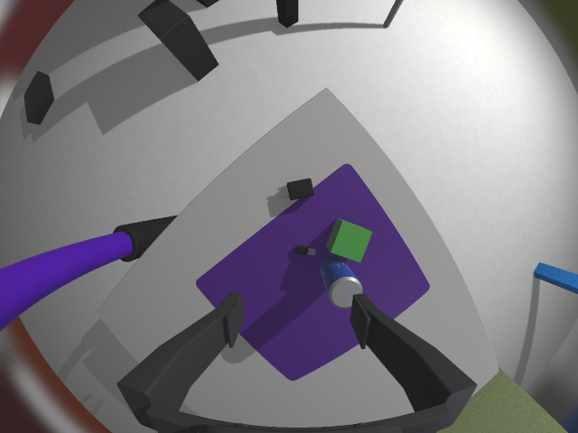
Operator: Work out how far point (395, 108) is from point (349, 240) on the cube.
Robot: ~125 cm
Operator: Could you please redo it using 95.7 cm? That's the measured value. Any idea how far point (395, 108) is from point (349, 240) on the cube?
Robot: 95.7 cm
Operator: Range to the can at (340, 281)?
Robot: ~24.6 cm
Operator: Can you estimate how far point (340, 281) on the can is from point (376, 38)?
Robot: ~129.2 cm
